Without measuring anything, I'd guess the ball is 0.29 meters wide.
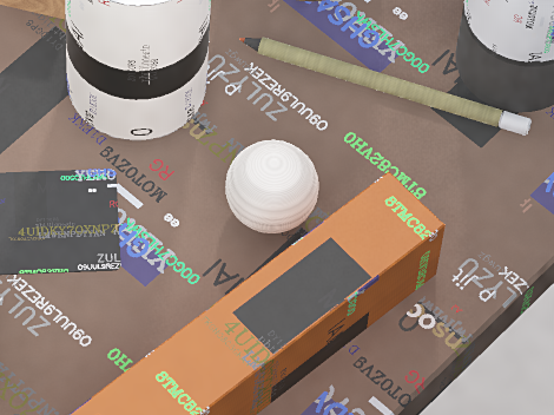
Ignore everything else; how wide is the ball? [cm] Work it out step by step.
Depth: about 145.4 cm
Edge pixels: (231, 207), (313, 166)
Size in pixels = sqrt((313 - 231)^2 + (207 - 166)^2) = 92 px
Focal length: about 3200 px
True size = depth * size in pixels / focal length = 145.4 * 92 / 3200 = 4.2 cm
